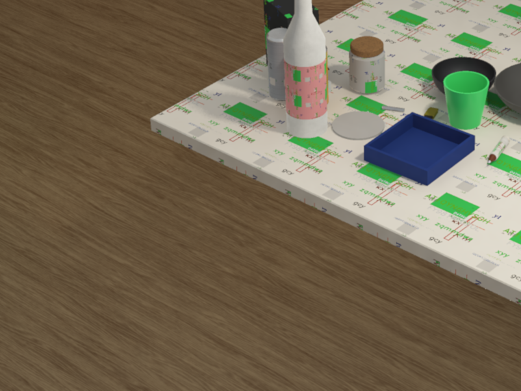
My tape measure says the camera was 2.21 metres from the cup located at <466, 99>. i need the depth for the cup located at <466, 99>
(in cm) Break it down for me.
Distance ≈ 221.0 cm, as given
So the depth is 221.0 cm.
